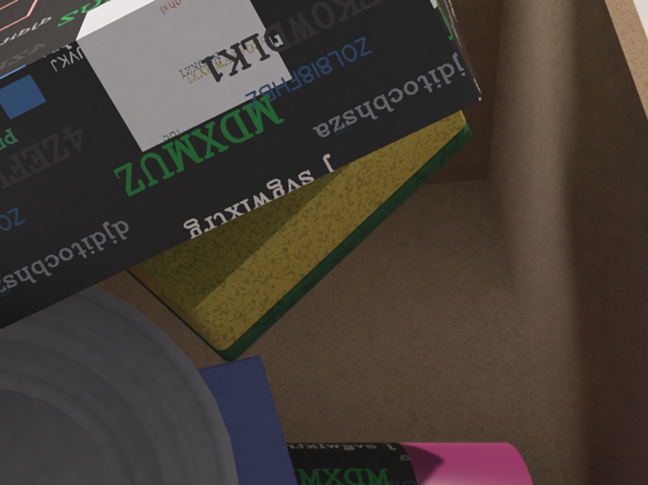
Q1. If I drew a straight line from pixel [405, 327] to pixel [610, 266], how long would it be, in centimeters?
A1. 17.9 cm

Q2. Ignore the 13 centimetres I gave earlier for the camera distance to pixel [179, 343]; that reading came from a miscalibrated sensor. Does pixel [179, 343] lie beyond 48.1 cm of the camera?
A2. Yes

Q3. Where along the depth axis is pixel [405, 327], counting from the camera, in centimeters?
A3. 69.2 cm

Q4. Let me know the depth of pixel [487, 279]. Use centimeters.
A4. 71.1 cm

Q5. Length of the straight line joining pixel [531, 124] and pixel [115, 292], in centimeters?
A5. 20.4 cm

